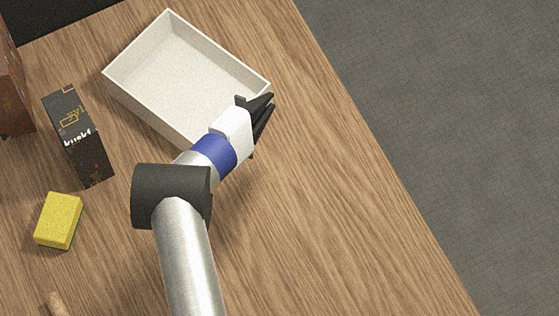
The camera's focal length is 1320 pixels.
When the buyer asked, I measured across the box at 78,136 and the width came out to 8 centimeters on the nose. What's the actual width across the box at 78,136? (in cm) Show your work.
Real size = 8.0 cm (from the question)
There's nothing to calculate: the width is 8.0 cm.
